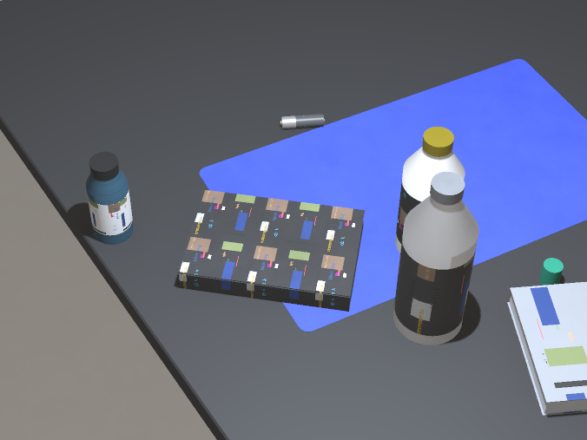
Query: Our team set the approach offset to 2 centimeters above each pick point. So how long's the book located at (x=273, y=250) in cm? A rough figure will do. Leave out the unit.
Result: 18
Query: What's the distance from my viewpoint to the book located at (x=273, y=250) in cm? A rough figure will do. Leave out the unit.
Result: 123
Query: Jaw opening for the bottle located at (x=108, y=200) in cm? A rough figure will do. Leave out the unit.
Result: 4
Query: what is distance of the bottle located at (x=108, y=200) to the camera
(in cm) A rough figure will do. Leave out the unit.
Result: 122
